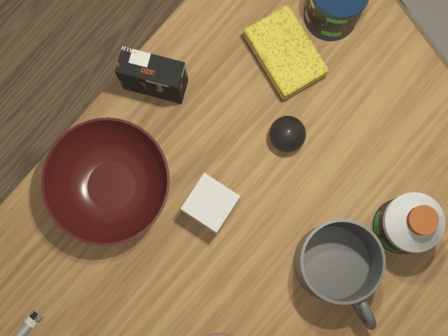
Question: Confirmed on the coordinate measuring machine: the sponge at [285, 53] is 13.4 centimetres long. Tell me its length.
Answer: It's 13.4 centimetres long.

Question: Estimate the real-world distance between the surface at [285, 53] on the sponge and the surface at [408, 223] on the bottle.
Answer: I get 34.7 centimetres.

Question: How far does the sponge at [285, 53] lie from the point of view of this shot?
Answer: The depth is 133.7 centimetres.

